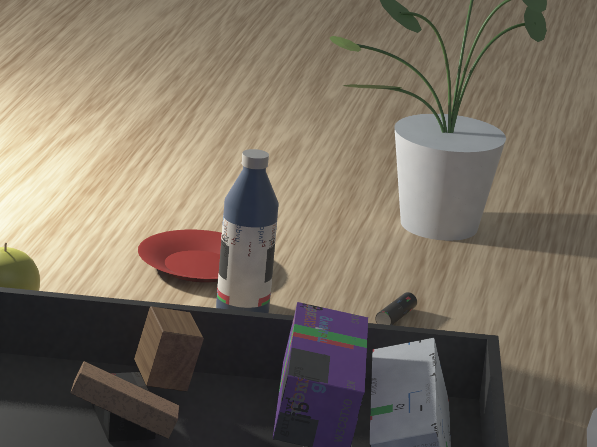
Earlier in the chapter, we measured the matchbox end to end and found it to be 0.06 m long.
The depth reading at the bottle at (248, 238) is 2.49 m.
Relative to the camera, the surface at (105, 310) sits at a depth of 2.36 m.
